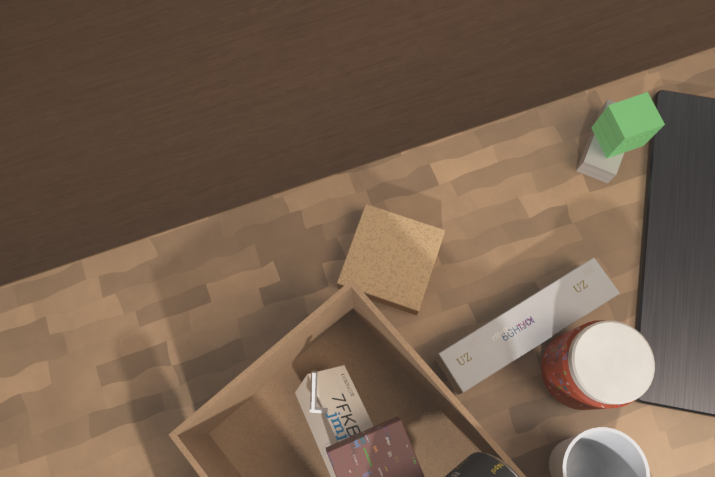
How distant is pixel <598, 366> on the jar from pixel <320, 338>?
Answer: 10.6 inches
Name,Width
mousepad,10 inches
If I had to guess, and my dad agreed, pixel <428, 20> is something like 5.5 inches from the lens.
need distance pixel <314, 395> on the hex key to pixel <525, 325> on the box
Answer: 8.6 inches
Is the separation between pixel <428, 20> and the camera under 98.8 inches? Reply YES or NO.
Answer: YES
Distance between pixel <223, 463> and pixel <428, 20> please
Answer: 59.3 inches
